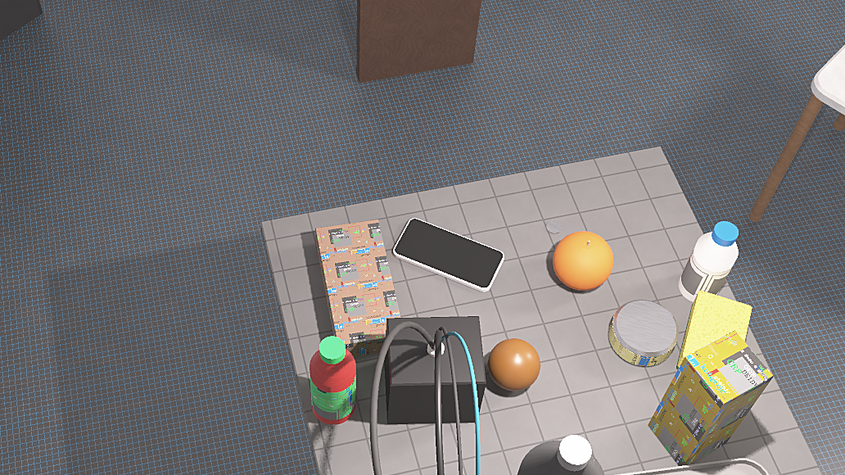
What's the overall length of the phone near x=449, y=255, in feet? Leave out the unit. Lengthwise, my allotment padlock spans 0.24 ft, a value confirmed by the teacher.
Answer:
0.5
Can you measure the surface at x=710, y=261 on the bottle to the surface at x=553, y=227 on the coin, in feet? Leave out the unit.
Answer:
0.8
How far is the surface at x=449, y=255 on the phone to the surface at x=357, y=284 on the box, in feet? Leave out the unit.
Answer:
0.5
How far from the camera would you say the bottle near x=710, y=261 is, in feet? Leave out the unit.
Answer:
4.7
